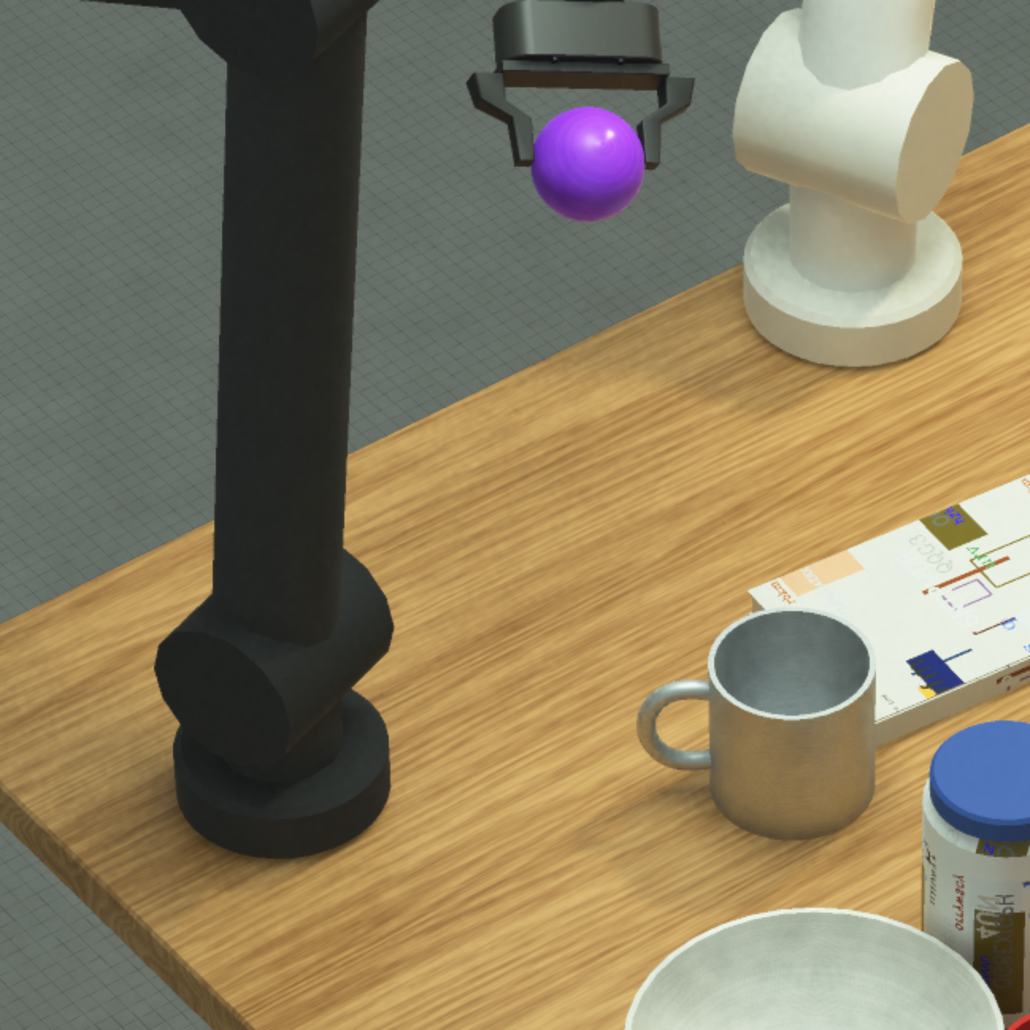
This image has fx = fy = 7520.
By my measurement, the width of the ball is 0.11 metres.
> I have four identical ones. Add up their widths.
That comes to 0.44 metres.
